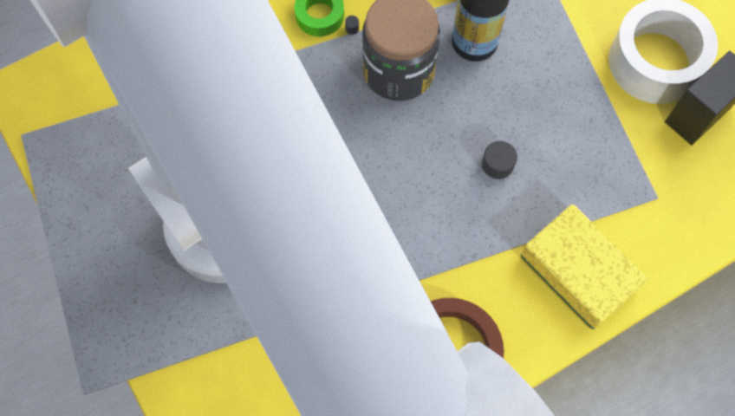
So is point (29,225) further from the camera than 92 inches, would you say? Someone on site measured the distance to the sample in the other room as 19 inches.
No
